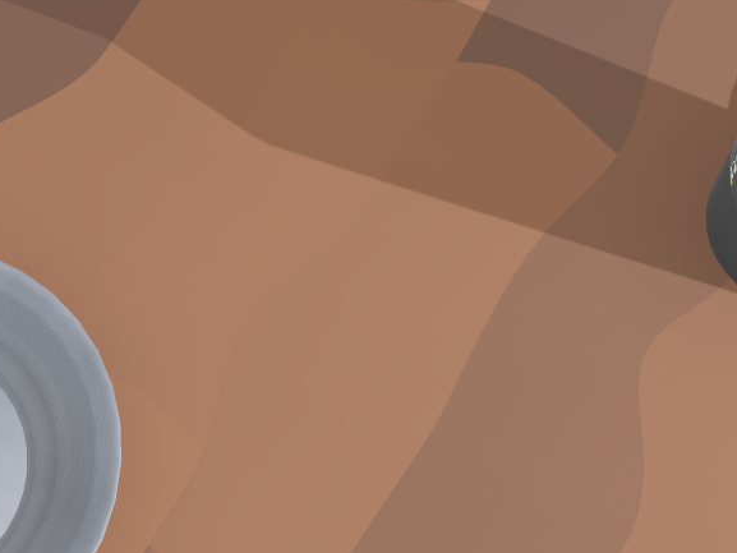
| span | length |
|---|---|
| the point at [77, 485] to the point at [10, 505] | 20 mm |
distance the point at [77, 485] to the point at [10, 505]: 20 mm
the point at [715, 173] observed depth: 524 mm
